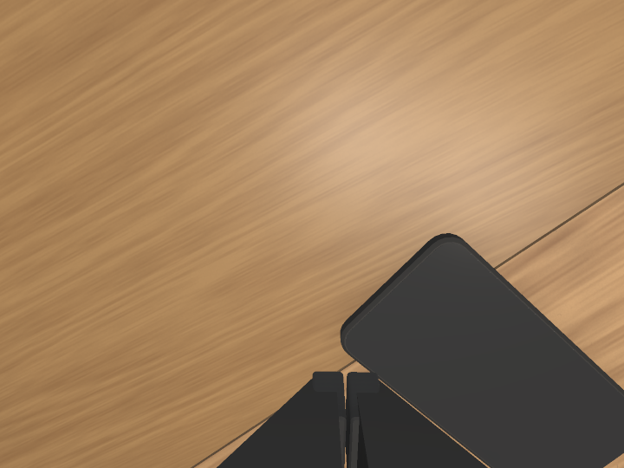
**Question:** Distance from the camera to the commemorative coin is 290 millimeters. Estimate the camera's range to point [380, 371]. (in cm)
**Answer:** 20.2

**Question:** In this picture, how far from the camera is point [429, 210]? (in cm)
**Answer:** 18.9

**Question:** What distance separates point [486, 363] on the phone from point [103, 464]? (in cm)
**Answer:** 19.3

